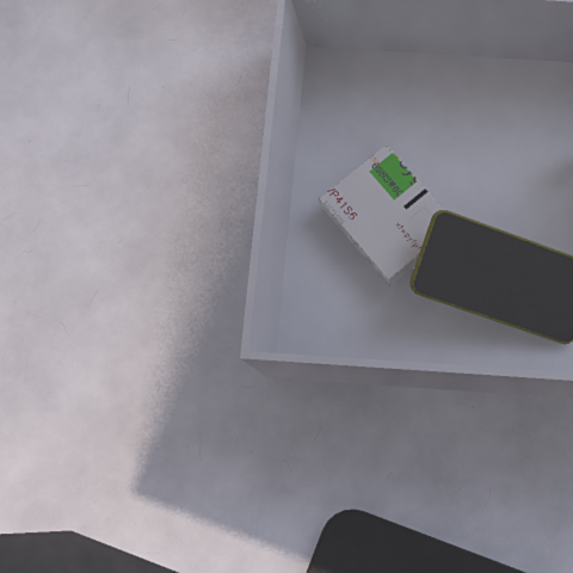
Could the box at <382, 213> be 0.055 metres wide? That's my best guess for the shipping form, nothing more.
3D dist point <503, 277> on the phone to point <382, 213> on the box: 0.114 metres
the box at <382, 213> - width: 0.076 metres
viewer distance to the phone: 0.905 metres
